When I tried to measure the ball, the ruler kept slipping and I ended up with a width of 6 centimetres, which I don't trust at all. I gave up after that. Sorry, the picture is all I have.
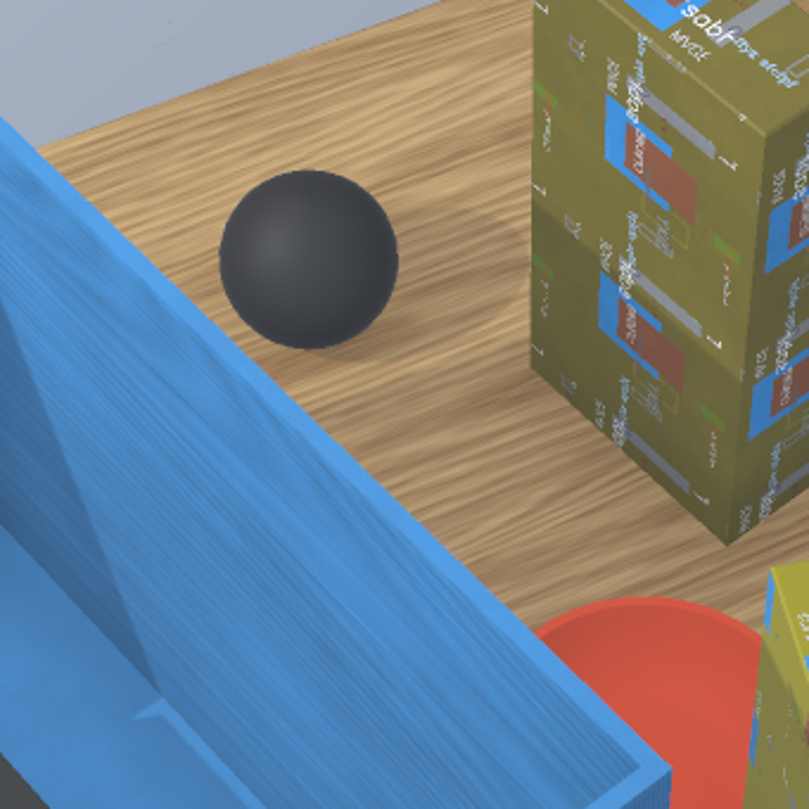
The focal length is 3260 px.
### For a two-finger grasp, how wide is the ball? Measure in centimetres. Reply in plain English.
5.6 centimetres wide.

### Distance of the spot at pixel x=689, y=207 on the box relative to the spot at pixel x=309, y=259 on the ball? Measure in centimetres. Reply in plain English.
Around 15.3 centimetres.

